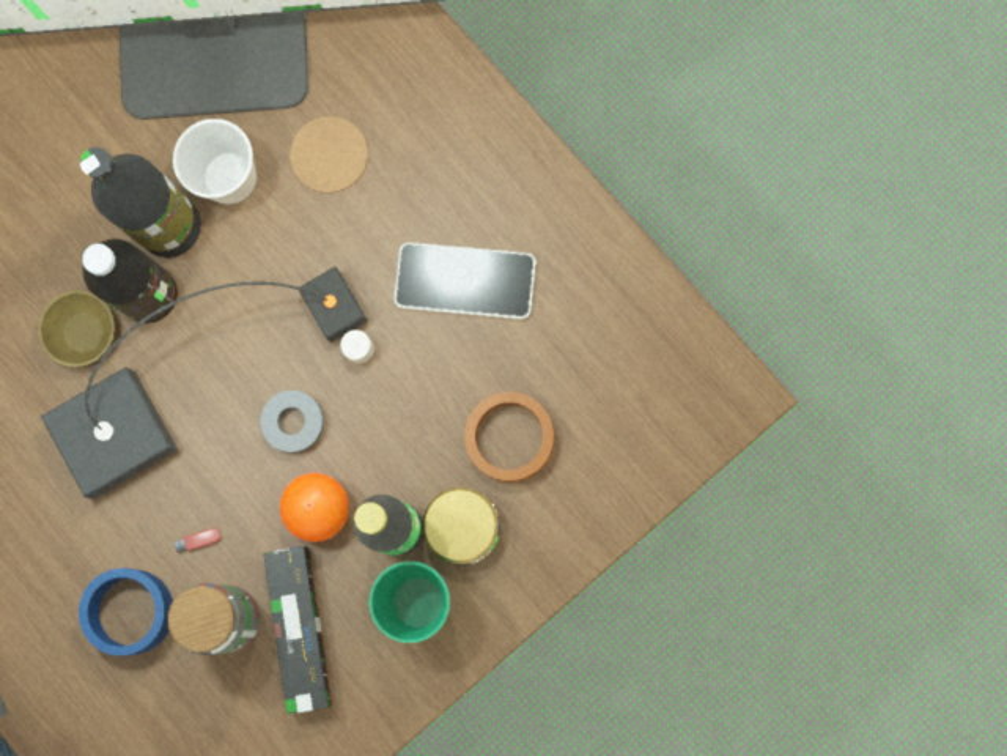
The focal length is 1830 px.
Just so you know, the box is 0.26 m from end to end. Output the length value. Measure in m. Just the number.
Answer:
0.26
